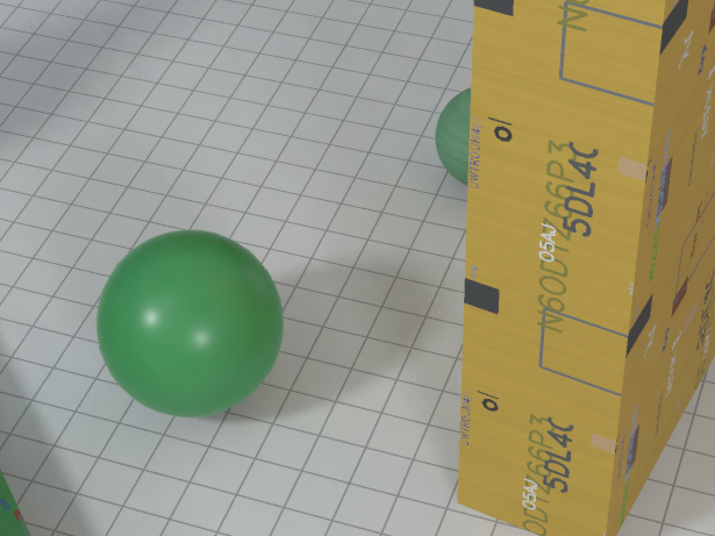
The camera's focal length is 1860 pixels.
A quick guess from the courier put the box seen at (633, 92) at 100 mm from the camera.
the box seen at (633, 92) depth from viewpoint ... 498 mm
